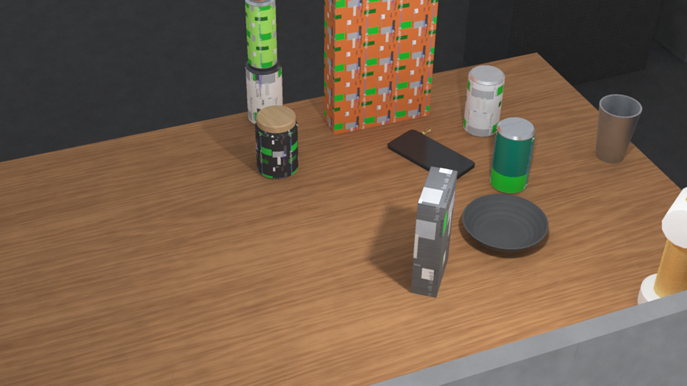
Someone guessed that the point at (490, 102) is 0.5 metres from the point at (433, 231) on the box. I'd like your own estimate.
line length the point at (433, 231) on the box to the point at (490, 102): 0.4 metres.
